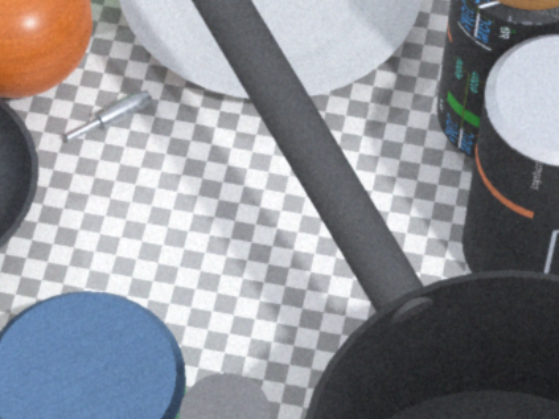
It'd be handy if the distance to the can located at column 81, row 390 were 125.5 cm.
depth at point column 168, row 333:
101.2 cm
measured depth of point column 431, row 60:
113.2 cm
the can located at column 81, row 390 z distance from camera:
99.4 cm
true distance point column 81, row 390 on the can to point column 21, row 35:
17.1 cm
